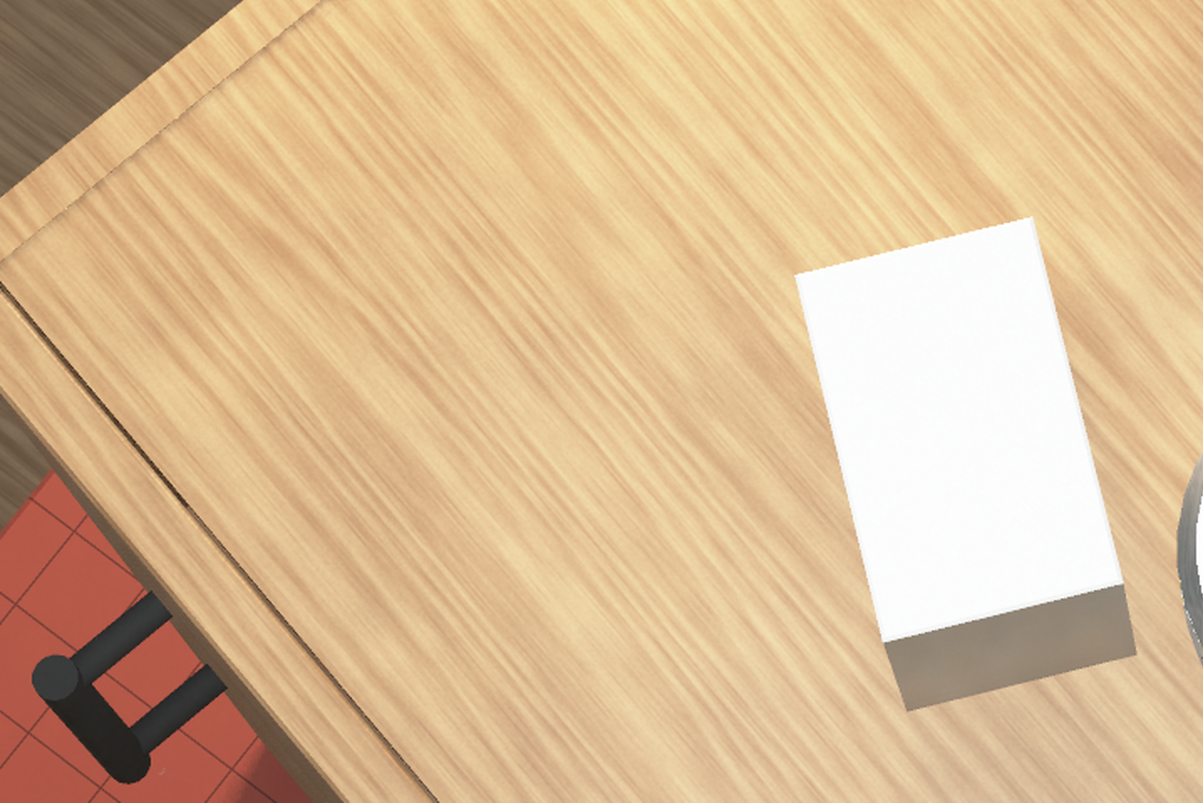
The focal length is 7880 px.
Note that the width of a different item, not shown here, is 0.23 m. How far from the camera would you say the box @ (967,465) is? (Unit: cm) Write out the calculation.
Real span ≈ 4.9 cm
Edges: (848, 494), (1086, 435)
Apparent span = √((1086 - 848)² + (494 - 435)²) = 245 px
Distance from the camera = focal length · real span / apparent span = 7880 · 4.9 / 245 = 157.6 cm
